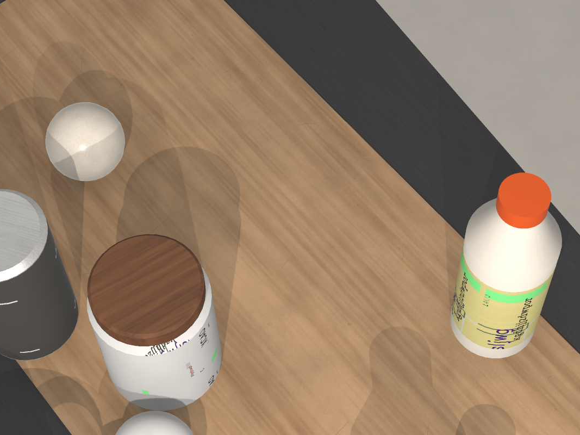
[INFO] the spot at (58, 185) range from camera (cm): 94
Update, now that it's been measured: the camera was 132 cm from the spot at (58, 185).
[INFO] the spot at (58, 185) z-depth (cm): 132
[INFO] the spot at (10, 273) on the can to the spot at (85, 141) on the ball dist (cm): 22
